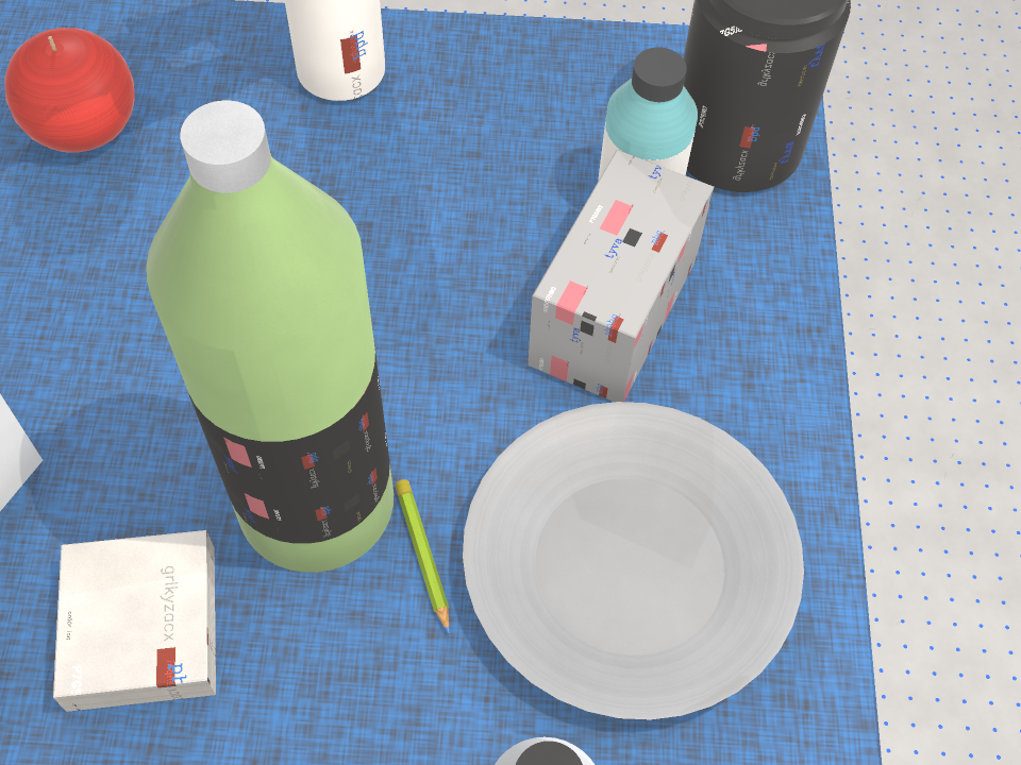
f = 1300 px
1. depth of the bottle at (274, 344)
That's 51.3 cm.
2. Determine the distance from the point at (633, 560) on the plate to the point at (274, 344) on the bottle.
Close to 28.3 cm.
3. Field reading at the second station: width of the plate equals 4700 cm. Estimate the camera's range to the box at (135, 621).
Maybe 67.1 cm.
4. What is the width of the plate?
Roughly 18.2 cm. The 4700 cm figure must have the wrong number or unit.
